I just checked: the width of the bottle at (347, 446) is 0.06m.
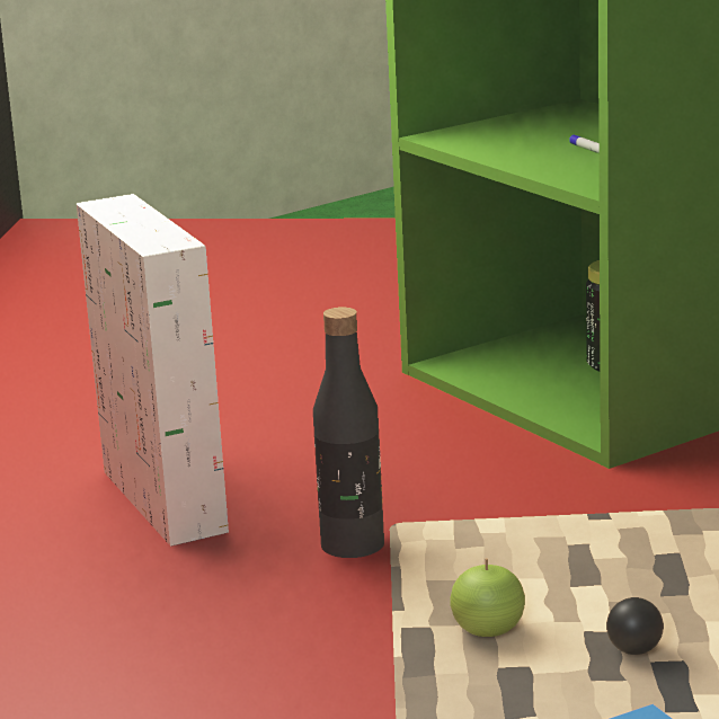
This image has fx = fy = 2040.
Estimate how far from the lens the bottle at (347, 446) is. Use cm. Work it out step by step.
Physical span = 6.0 cm (given)
Opposite edges: (315, 434), (378, 430)
Span in the image = √((378 − 315)² + (434 − 430)²) = 63 px
Distance from the camera = focal length × physical span / span in the image = 2040 × 6.0 / 63 = 194.3 cm
